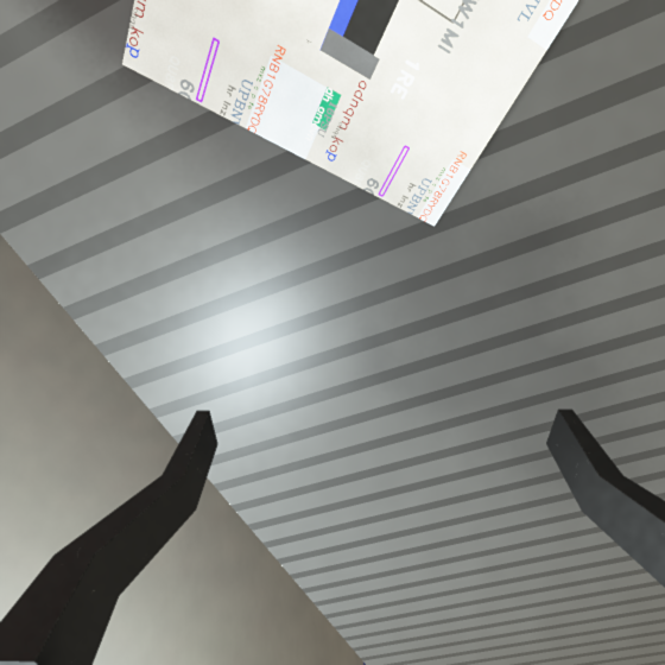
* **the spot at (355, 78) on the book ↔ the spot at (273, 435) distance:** 25.8 cm
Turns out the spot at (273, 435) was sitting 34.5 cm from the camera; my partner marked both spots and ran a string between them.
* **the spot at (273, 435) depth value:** 34.5 cm
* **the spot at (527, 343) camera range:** 29.7 cm
